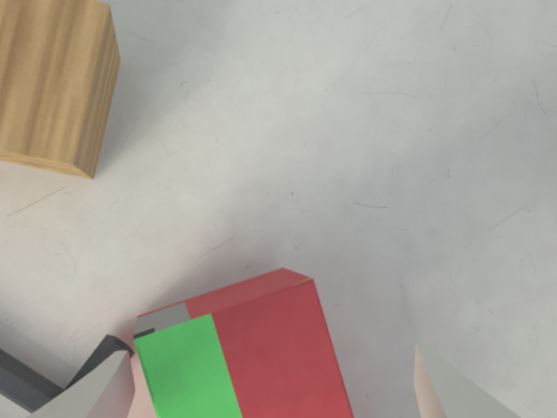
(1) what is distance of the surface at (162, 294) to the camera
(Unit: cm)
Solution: about 17.7 cm
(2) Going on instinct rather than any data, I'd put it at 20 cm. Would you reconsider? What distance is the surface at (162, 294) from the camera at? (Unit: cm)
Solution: about 17.7 cm
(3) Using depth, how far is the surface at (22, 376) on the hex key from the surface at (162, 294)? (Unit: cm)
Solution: about 4.3 cm
